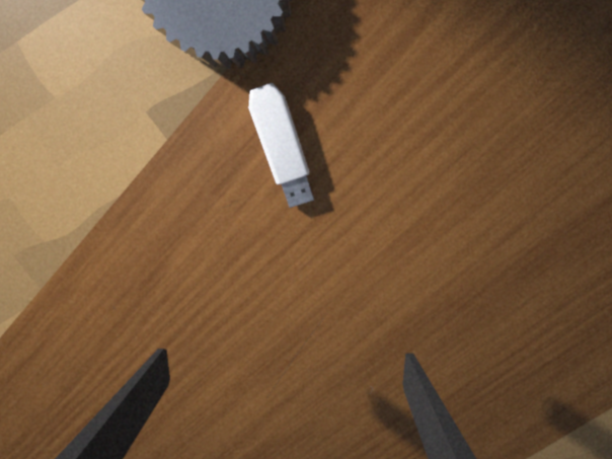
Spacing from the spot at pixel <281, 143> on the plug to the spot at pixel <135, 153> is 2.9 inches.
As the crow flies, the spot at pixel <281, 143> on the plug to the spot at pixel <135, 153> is 2.9 inches.
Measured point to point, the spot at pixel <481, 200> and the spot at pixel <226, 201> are 5.1 inches apart.
